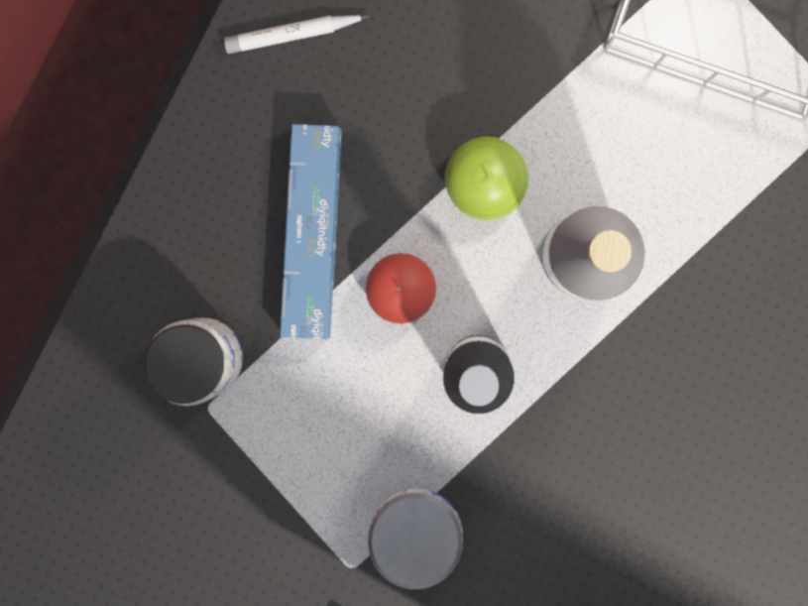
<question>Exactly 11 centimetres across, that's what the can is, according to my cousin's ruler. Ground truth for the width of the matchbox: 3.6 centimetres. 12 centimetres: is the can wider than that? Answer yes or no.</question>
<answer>no</answer>
